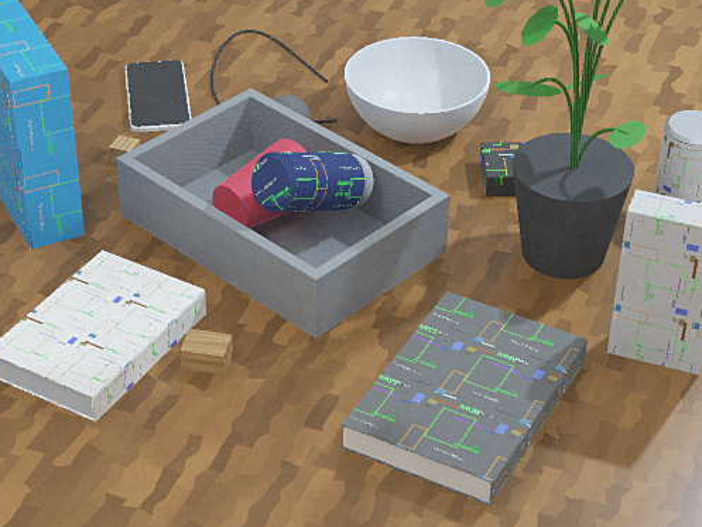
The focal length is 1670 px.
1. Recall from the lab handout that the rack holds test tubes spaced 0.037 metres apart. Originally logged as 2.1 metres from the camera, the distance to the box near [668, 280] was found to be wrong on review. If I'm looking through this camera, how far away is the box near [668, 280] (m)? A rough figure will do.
1.6 metres.
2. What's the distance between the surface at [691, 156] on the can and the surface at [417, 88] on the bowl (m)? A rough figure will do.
0.4 metres.
